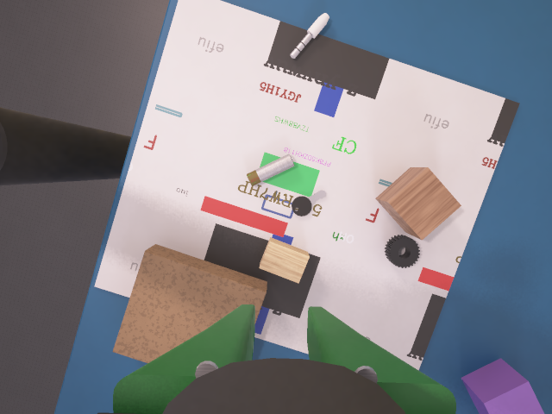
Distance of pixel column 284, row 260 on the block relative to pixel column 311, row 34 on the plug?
23.4 cm

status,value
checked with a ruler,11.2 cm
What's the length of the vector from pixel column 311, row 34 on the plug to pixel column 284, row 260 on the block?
11.2 cm

